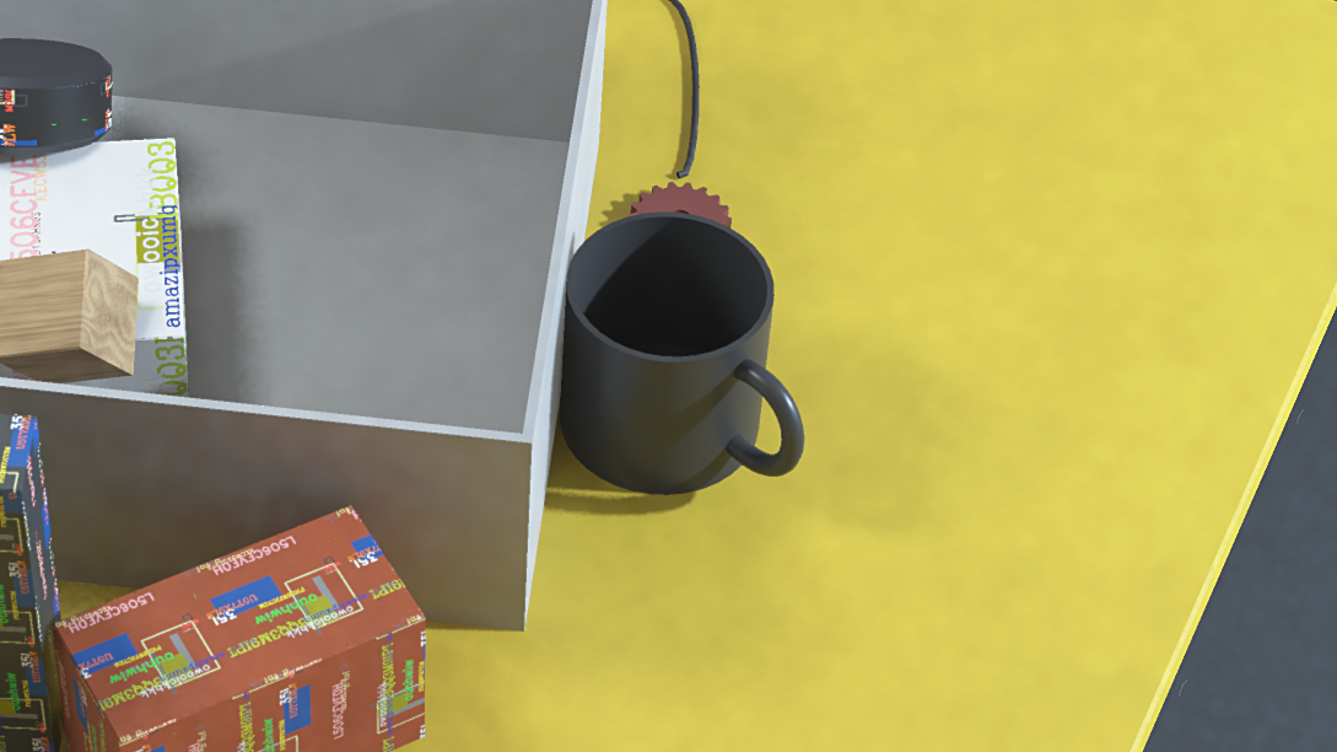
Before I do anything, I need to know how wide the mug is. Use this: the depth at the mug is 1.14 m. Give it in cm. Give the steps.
Distance from the camera ≈ 114.0 cm (given)
Opposite edges: (563, 371), (768, 334)
Span in pixels = √((768 − 563)² + (371 − 334)²) = 208 px
Focal length ≈ 3280 px
Actual span = distance from the camera × span in pixels / focal length = 114.0 × 208 / 3280 = 7.2 cm
